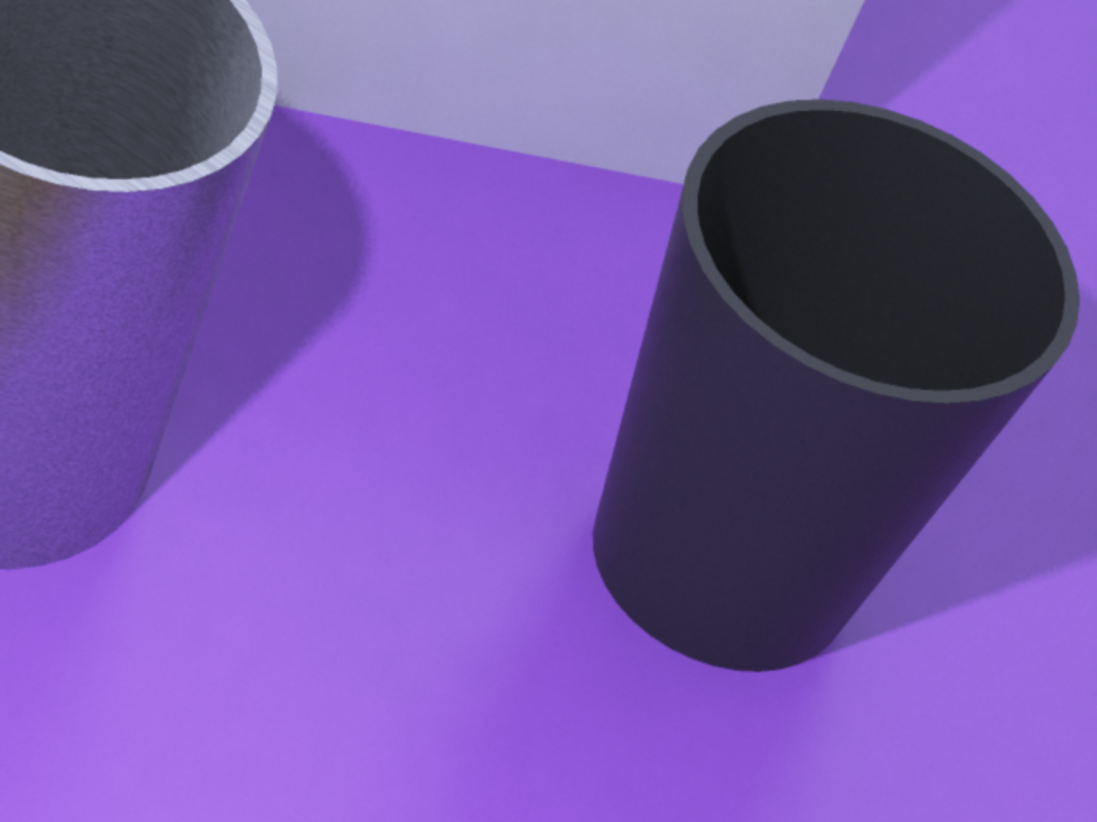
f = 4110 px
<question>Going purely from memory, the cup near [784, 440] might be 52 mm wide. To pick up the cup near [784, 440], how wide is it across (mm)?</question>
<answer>about 72 mm</answer>
